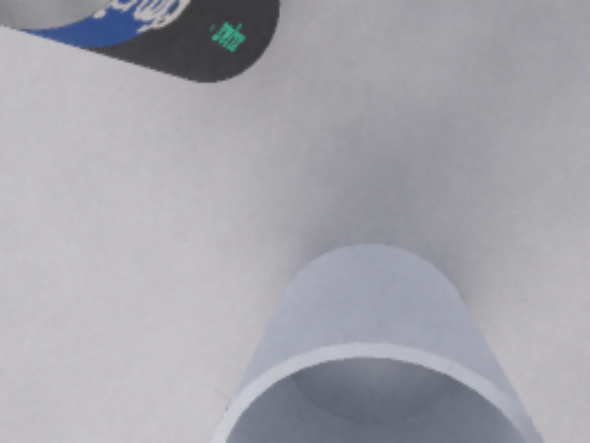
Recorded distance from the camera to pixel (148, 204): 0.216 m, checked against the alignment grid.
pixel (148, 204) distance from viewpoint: 0.216 m
